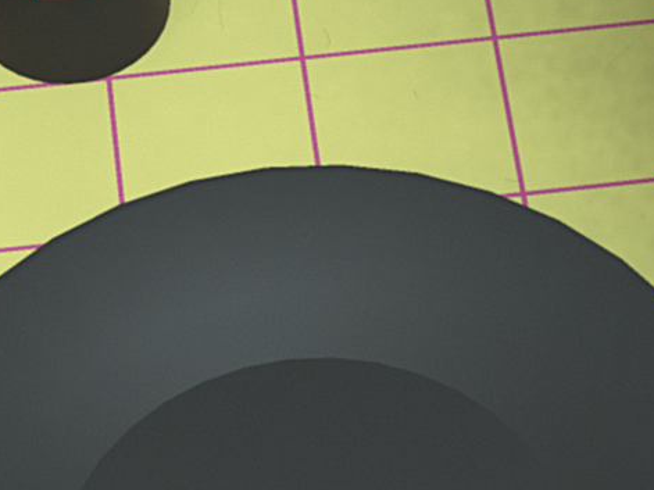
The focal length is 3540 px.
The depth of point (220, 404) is 973 mm.
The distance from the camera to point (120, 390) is 973 mm.
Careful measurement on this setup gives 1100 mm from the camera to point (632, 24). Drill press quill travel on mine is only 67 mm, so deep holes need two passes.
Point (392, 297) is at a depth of 1031 mm.
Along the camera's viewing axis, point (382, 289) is 1032 mm out.
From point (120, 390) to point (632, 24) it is 207 mm.
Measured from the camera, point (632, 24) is 1100 mm away.
